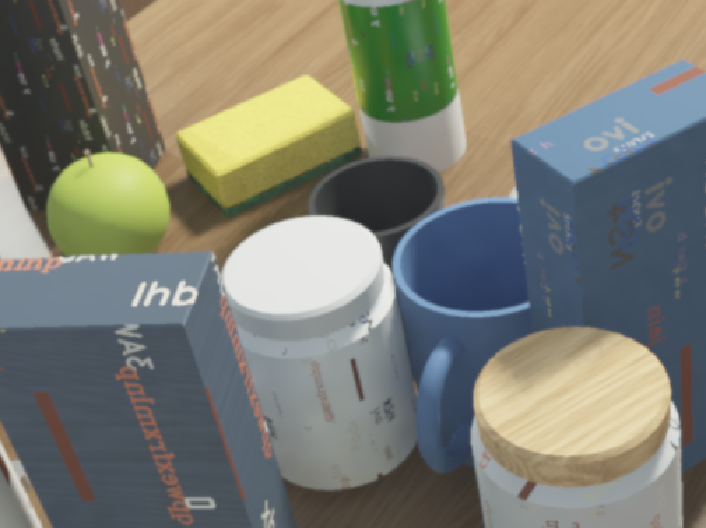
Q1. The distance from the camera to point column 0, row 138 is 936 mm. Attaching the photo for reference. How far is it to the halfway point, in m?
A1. 0.468

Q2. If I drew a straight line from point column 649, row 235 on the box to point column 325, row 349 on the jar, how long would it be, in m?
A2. 0.168

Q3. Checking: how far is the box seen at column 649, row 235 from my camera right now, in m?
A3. 0.561

